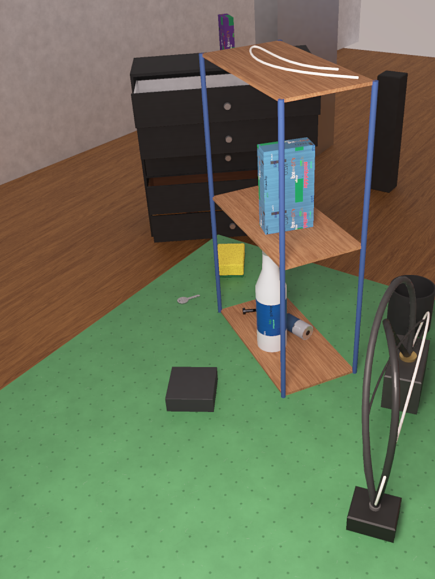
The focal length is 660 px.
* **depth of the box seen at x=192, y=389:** 119 centimetres.
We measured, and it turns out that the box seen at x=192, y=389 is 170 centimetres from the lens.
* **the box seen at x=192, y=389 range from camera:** 170 centimetres.
